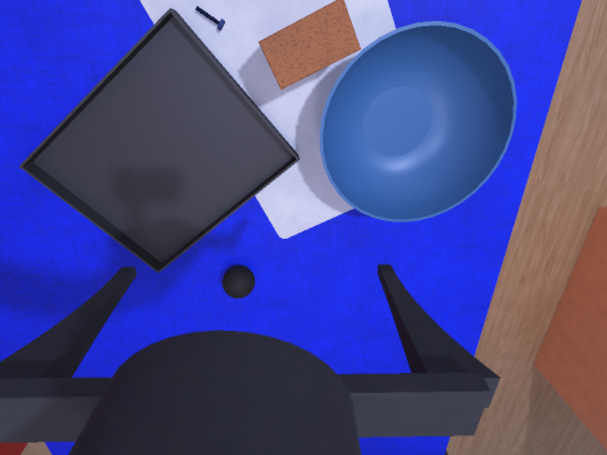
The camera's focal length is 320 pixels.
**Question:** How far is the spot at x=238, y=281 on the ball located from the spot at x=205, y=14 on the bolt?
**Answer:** ~27.6 centimetres

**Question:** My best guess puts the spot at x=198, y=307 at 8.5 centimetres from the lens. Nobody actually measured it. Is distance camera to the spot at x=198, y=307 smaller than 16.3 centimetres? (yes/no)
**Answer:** no

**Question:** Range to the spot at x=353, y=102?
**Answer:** ~31.4 centimetres

